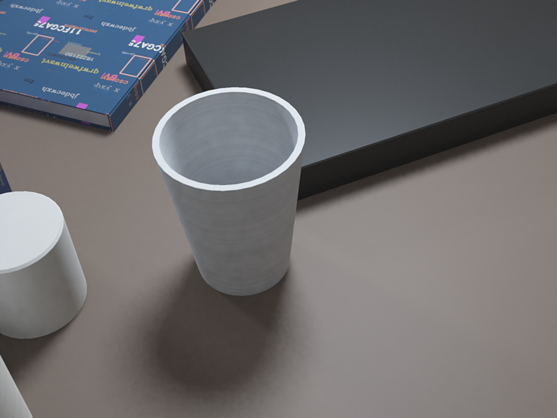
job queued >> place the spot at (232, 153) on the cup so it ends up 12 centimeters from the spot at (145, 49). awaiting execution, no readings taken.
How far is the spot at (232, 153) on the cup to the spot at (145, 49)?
~15.6 centimeters
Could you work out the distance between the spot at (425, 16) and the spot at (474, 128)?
~9.4 centimeters
